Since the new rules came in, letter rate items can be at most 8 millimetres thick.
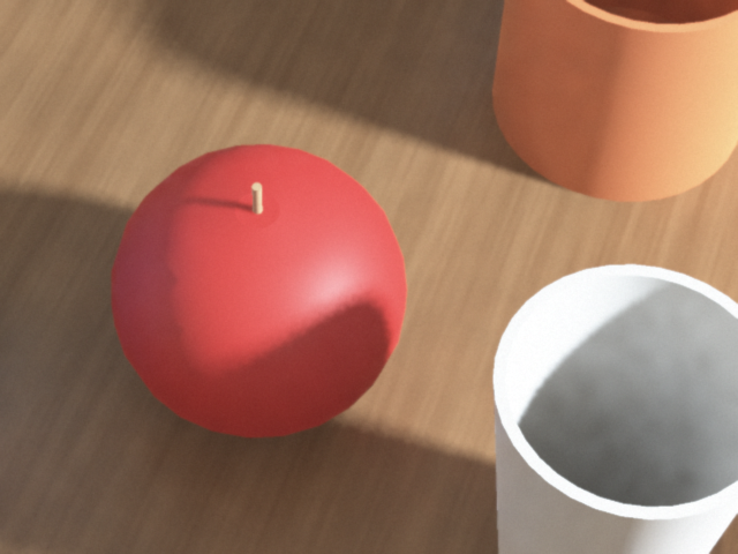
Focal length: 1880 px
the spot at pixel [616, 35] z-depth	535 millimetres.
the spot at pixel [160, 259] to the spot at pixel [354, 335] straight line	55 millimetres.
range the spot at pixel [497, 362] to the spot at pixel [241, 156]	108 millimetres.
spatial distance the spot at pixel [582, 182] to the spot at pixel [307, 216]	128 millimetres.
